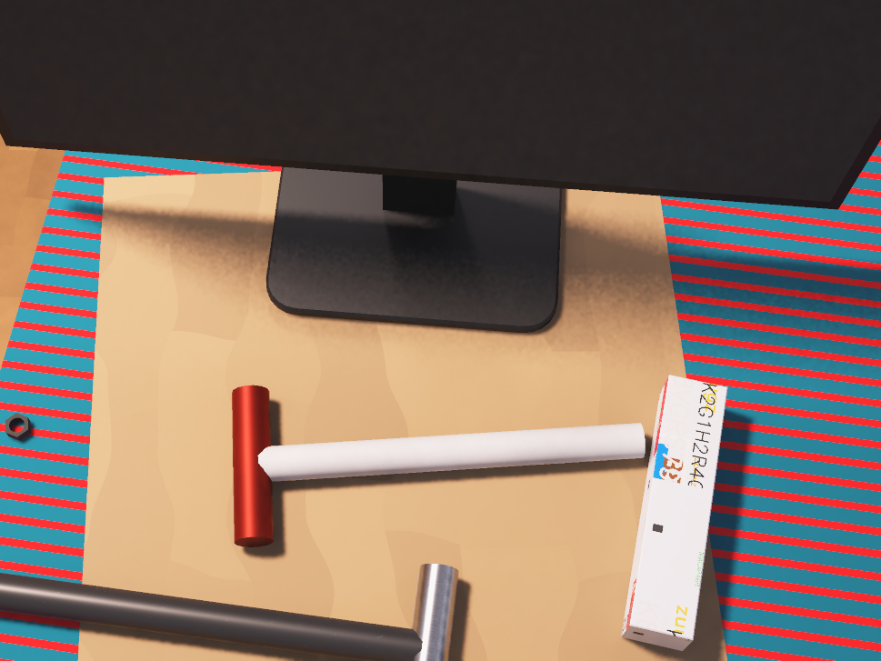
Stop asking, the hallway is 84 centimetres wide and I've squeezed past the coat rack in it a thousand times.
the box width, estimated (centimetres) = 4.6
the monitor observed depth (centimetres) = 85.9
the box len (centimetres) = 18.4
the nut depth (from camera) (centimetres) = 99.7
